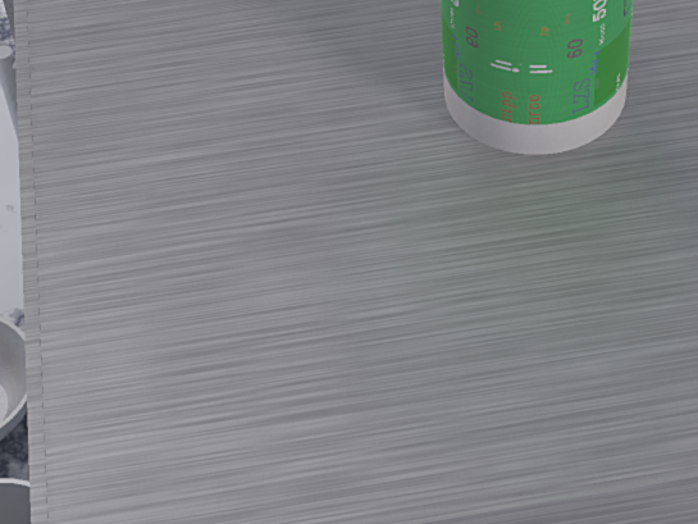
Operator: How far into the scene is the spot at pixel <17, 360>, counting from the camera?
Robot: Approximately 1.205m.
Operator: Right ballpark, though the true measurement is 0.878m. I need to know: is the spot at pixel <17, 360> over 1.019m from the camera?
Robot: No.
